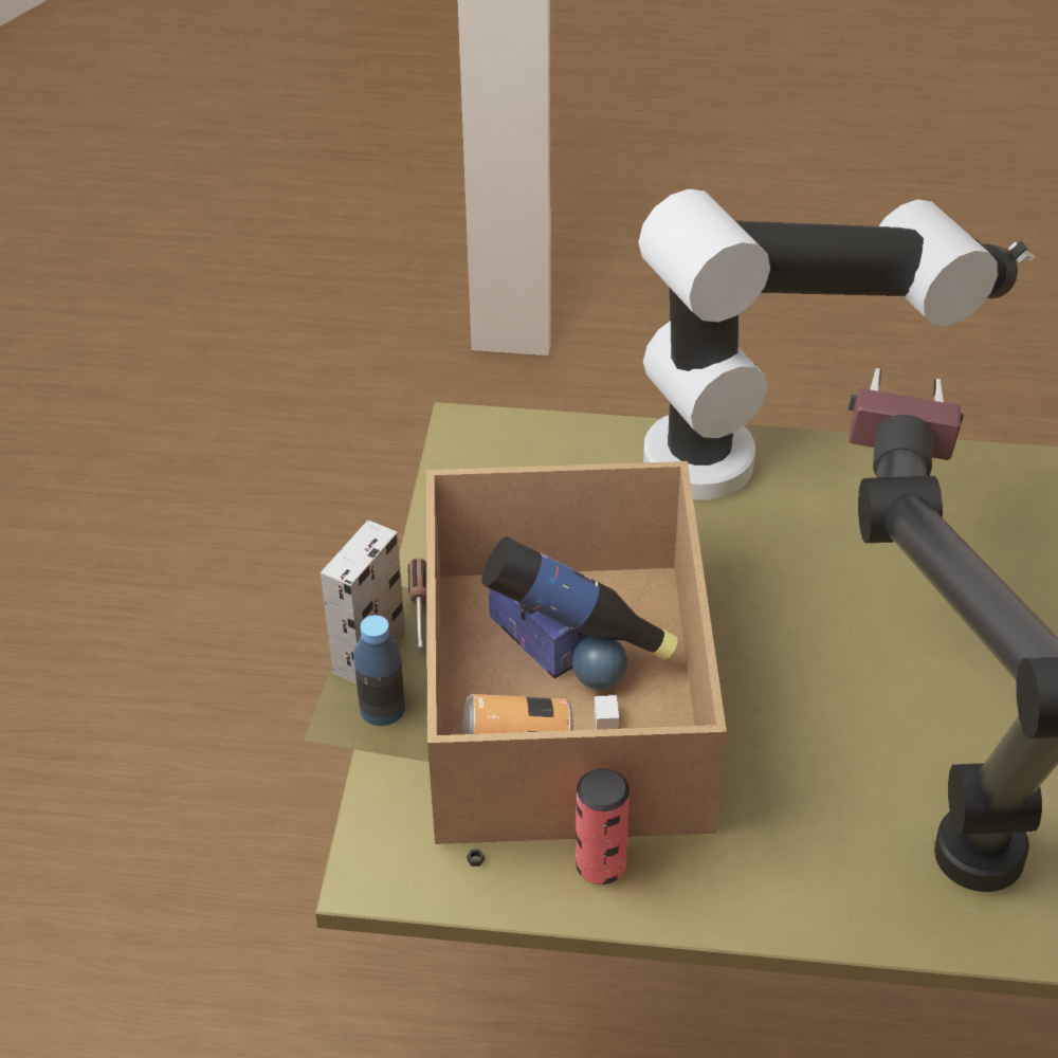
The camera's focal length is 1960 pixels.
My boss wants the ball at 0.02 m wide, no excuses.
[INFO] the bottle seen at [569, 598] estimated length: 0.24 m.
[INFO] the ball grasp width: 0.06 m.
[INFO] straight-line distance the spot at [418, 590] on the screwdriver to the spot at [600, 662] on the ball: 0.26 m.
